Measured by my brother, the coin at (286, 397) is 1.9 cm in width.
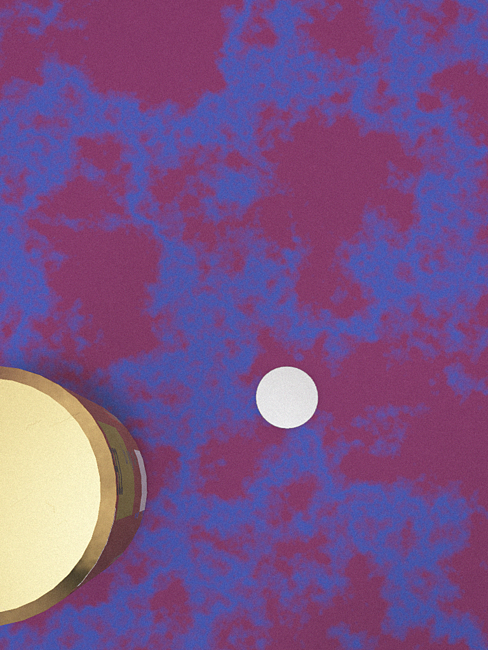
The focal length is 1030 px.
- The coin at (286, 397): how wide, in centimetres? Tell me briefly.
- 1.9 cm
